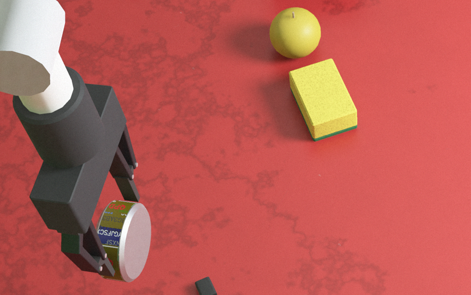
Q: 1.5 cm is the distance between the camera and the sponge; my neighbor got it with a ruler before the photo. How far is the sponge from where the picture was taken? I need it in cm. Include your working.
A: 1.5 cm can't be right, so I'll go by the picture.
True size ≈ 9.7 cm
Endpoints: (308, 65), (338, 134)
Size in the image = √((338 − 308)² + (134 − 65)²) = 75 px
Focal length ≈ 1160 px
Depth = focal length × true size / size in the image = 1160 × 9.7 / 75 = 150.0 cm
